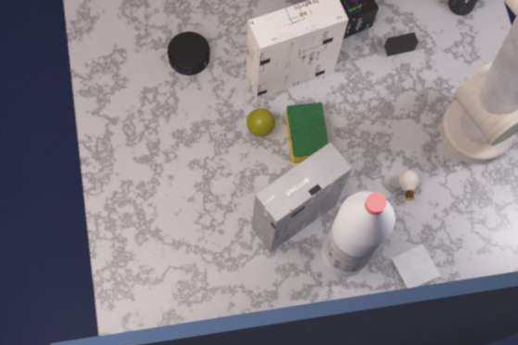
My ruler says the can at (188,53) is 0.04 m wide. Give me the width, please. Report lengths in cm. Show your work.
Physical span = 4.0 cm (given)
So the width is 4.0 cm.
